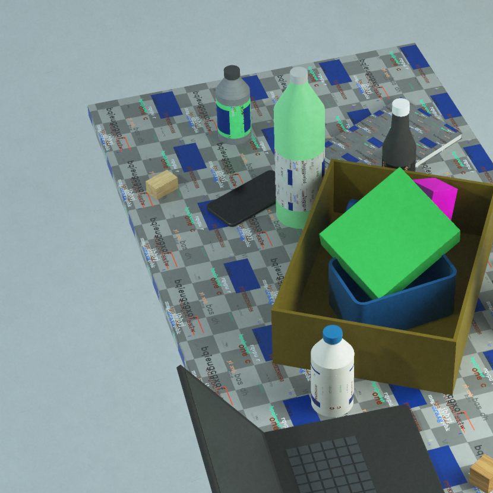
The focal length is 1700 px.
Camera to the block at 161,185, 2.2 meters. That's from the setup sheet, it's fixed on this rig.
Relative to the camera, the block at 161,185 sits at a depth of 2.2 meters.
